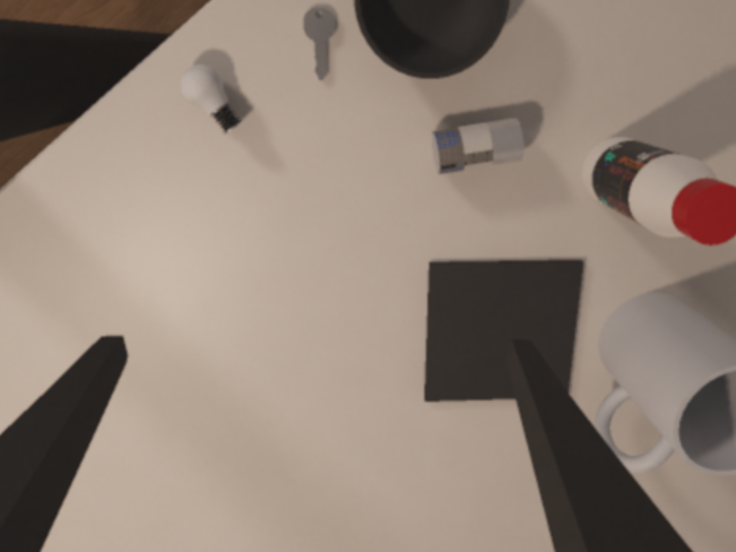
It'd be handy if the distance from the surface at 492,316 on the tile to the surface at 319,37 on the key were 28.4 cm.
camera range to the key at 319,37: 34 cm
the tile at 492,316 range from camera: 40.7 cm
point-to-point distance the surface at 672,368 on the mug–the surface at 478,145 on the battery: 16.7 cm
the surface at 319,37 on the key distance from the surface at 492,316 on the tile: 20.8 cm
